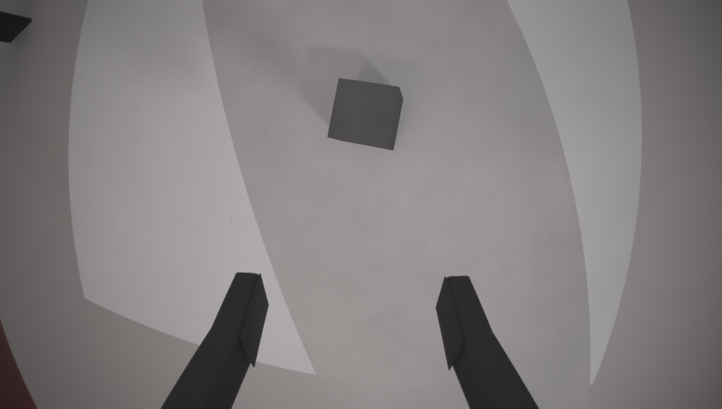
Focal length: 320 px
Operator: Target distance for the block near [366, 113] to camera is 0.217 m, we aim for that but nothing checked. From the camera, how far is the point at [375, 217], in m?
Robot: The z-distance from the camera to the point at [375, 217] is 0.242 m.
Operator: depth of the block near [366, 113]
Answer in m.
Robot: The distance between the lens and the block near [366, 113] is 0.195 m.
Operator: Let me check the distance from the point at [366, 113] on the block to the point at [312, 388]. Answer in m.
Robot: In the real scene, the point at [366, 113] on the block and the point at [312, 388] are separated by 1.092 m, point to point.
